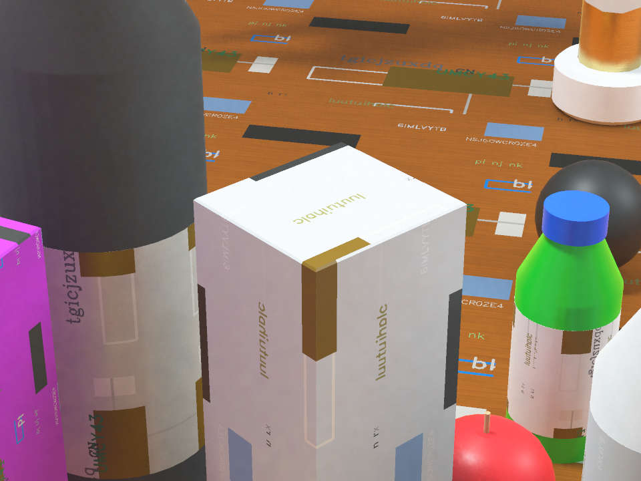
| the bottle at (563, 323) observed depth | 698 millimetres. |
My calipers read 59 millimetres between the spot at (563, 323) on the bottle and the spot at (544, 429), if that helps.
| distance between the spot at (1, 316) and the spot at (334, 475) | 135 millimetres. |
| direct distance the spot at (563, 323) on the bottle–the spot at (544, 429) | 59 millimetres. |
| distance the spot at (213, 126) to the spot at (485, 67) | 218 millimetres. |
